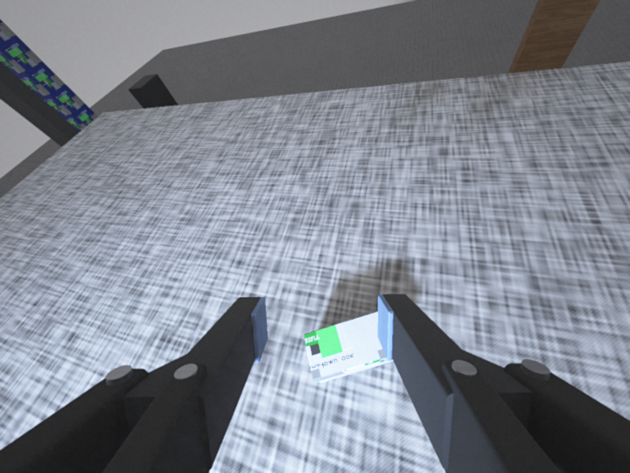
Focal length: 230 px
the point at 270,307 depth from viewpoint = 26.3cm
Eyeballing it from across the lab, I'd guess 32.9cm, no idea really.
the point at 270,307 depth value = 26.3cm
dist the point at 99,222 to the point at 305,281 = 40.7cm
